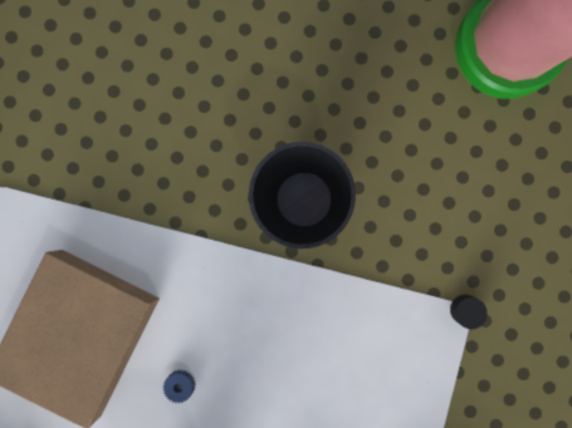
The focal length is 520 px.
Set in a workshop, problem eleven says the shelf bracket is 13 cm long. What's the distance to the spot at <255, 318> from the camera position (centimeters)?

44.1

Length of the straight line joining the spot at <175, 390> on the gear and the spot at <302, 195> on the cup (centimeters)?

19.5

